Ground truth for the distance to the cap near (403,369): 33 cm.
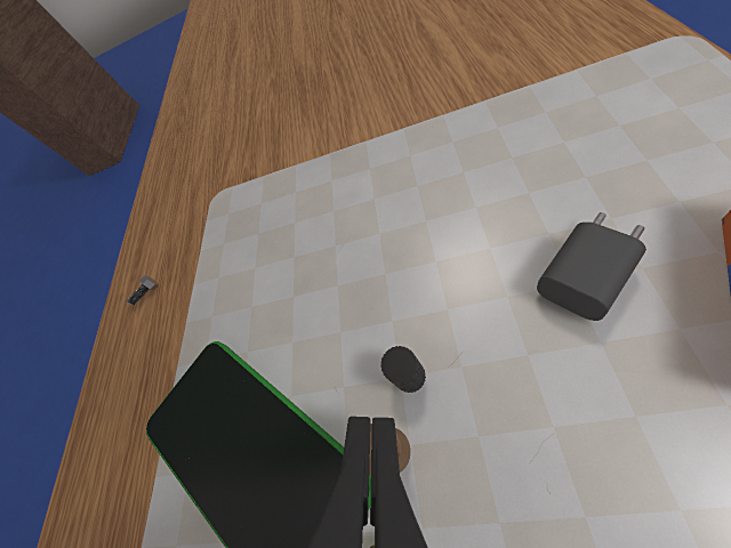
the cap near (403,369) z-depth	33 cm
